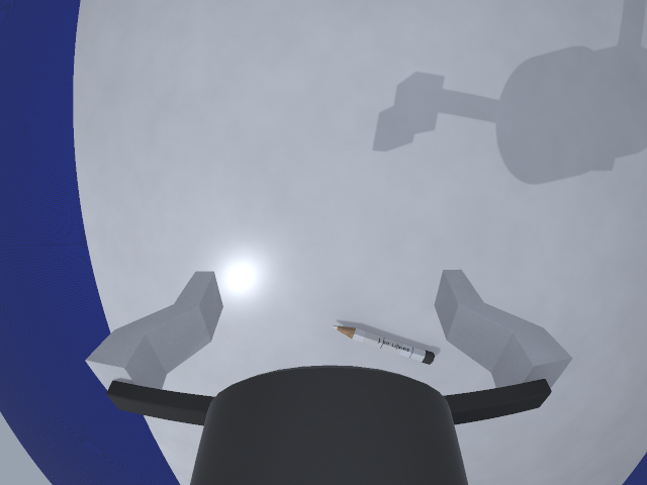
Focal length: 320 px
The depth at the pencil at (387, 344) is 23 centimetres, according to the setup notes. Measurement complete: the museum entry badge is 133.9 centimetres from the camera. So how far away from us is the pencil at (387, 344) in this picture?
23 centimetres.
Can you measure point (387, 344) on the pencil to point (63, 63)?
165.8 centimetres.
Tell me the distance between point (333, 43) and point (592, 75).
19.7 centimetres.
